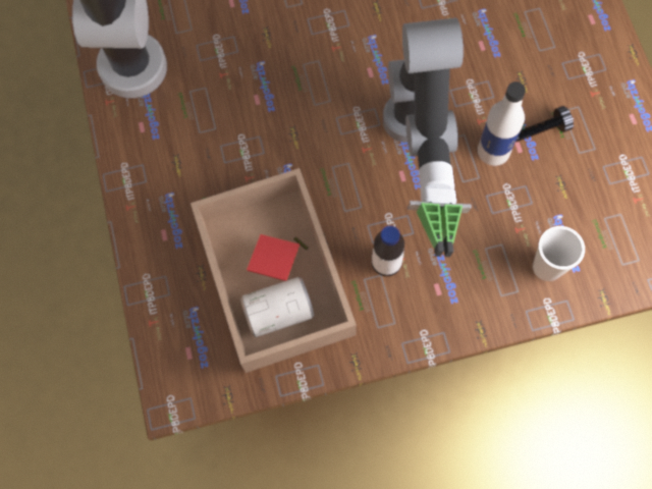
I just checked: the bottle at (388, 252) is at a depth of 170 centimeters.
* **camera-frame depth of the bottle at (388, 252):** 170 centimeters.
